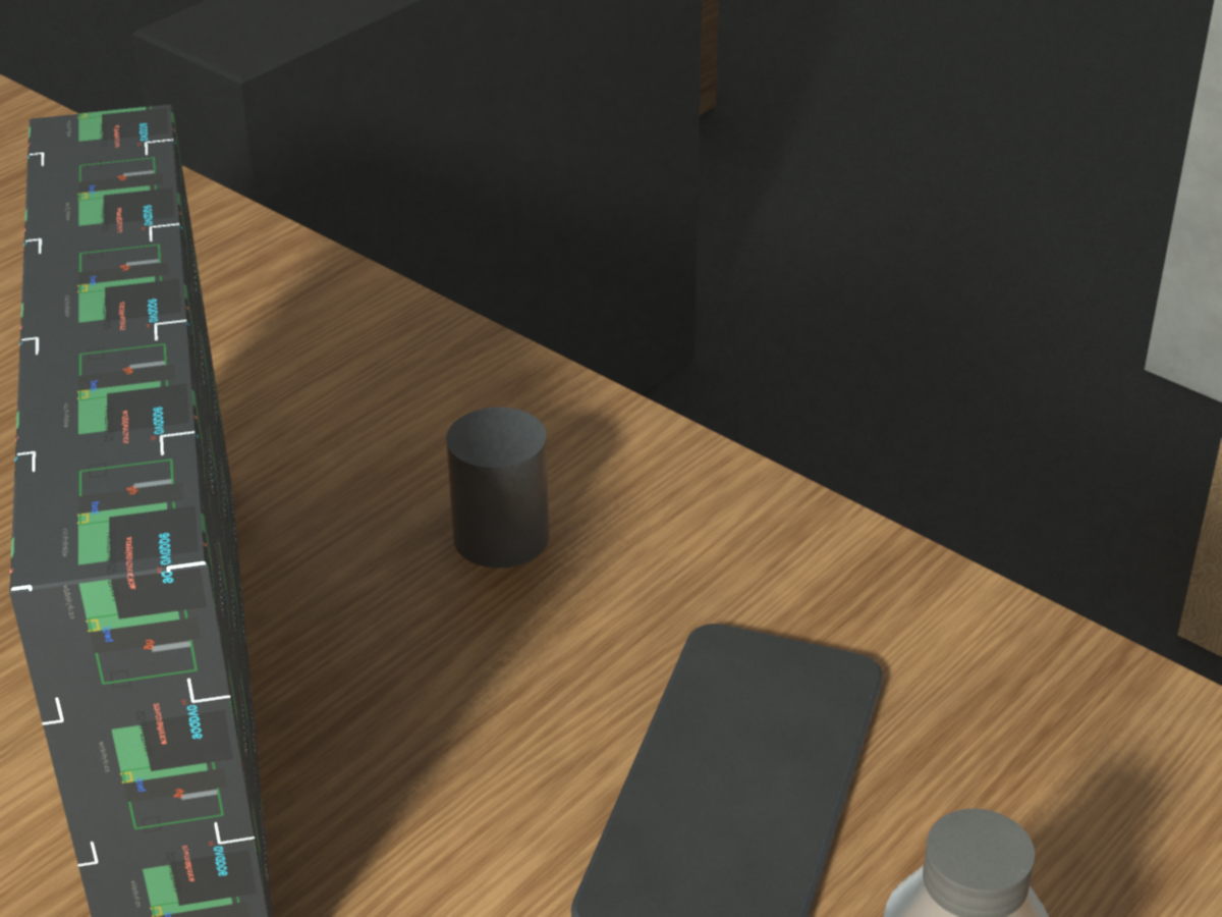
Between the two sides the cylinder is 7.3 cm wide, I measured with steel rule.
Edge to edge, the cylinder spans 7.3 cm.
